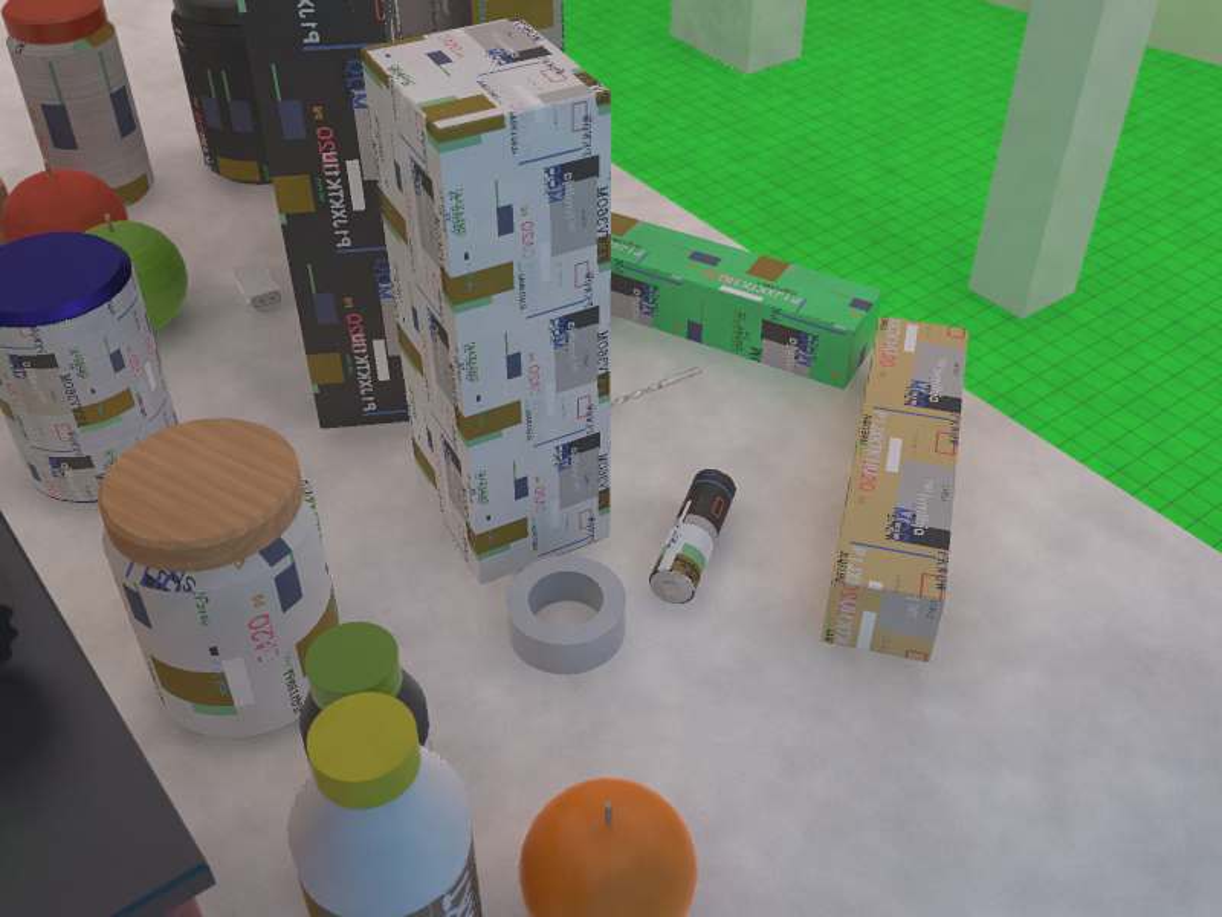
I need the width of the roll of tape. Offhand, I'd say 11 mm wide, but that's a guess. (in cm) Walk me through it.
Depth ≈ 52.4 cm
Endpoints: (507, 614), (625, 614)
Size in the image = 625 − 507 = 118 px
Focal length ≈ 1260 px
Actual size = depth × size in the image ÷ focal length = 52.4 × 118 ÷ 1260 = 4.9 cm
